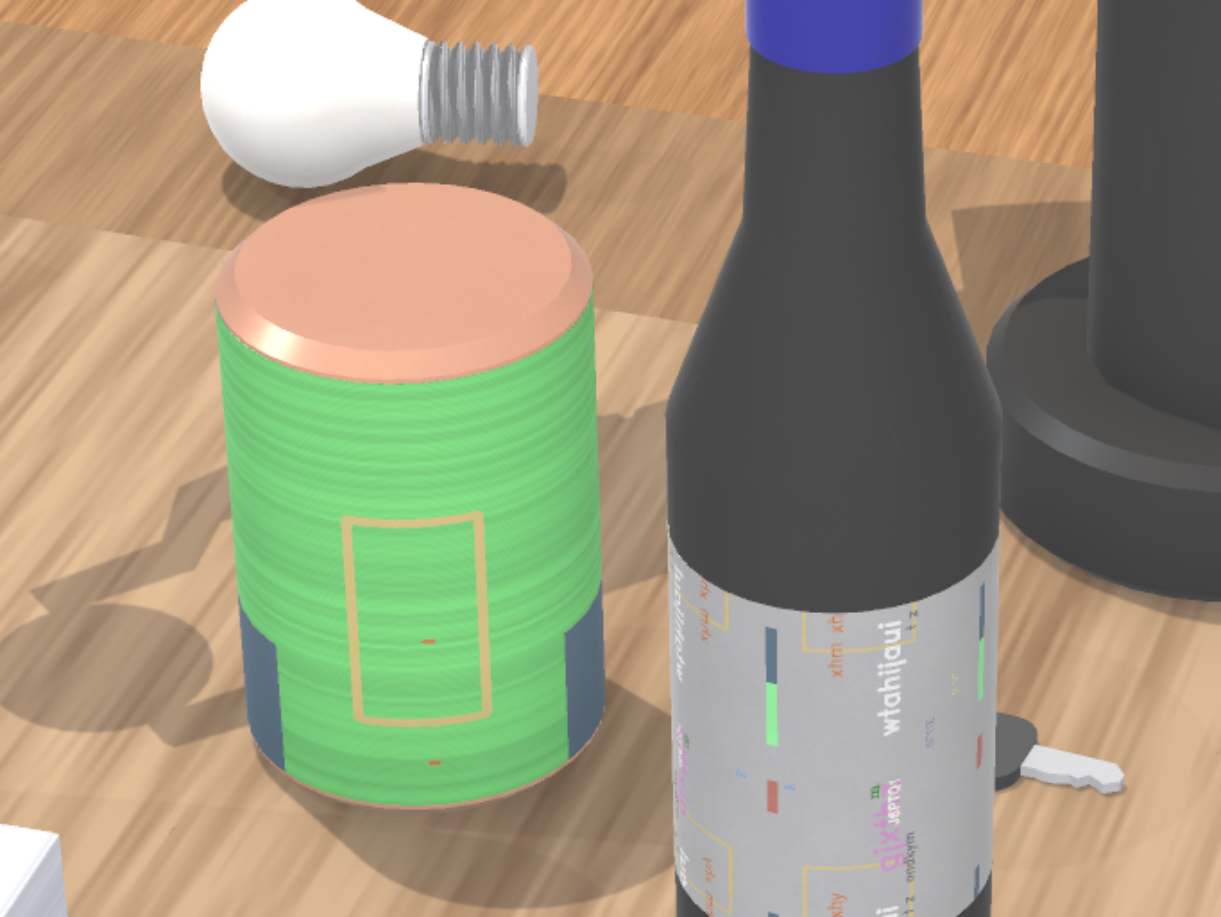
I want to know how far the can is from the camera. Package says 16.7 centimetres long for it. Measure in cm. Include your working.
Real size = 16.7 cm, as given
Opposite edges: (401, 183), (419, 811)
Apparent size = sqrt((419 - 401)**2 + (811 - 183)**2) = 628 px
Focal length ~ 5010 px
Depth = focal length * real size / apparent size = 5010 * 16.7 / 628 = 133.2 cm
